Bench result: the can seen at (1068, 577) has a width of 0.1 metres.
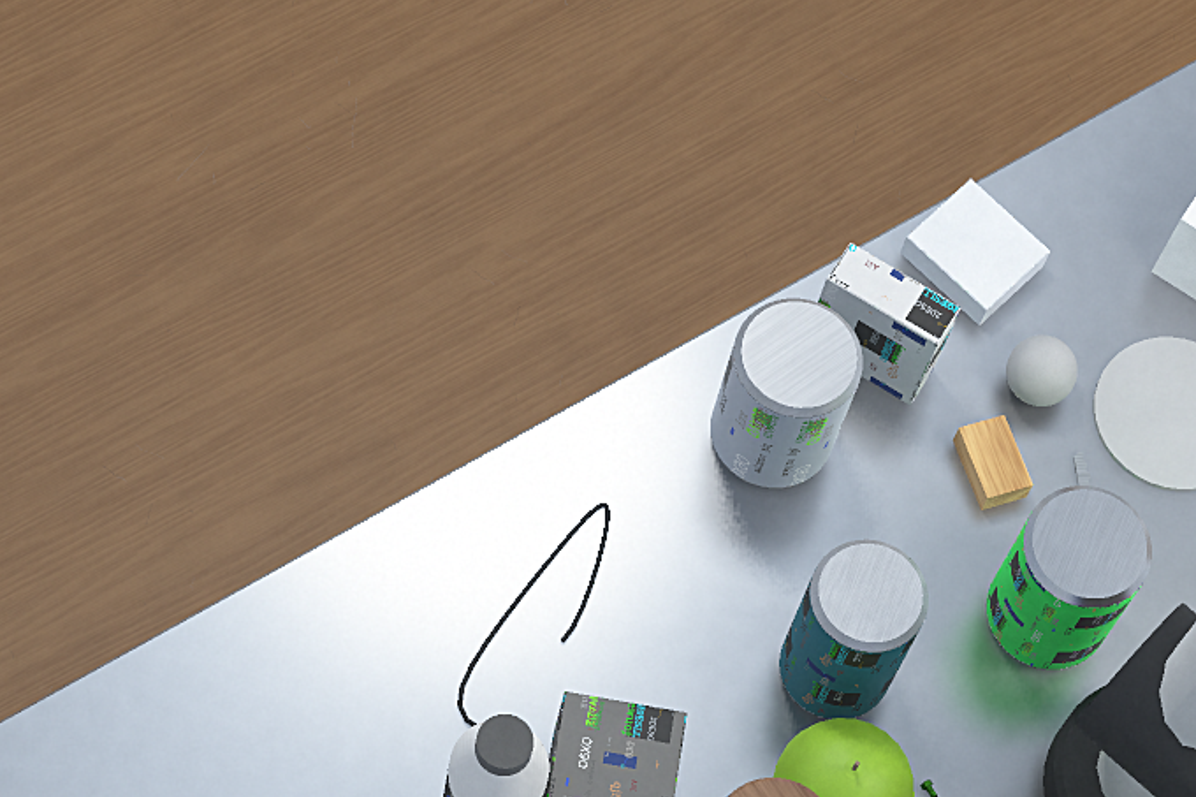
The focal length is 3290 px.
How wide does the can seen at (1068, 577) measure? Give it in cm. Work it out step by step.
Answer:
Actual span = 10.0 cm (from the question)
No estimate is needed, so the answer is 10.0 cm.
